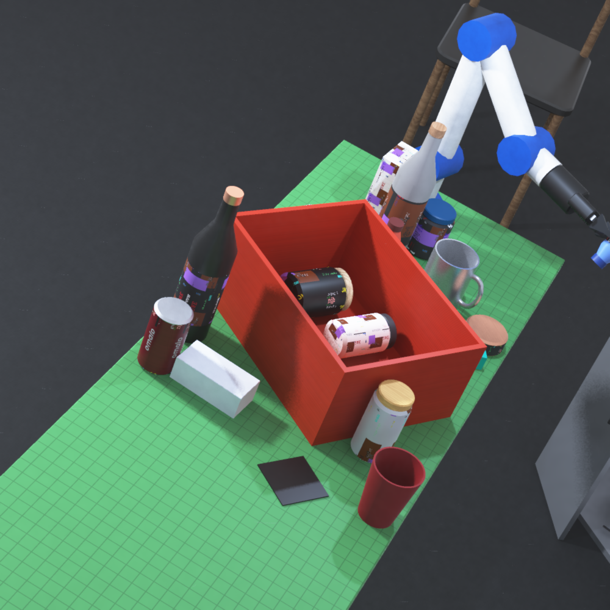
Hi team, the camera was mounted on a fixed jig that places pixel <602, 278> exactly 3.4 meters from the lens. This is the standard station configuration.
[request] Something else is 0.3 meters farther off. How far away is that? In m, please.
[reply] 3.7 meters
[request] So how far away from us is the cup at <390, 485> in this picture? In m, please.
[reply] 1.69 meters
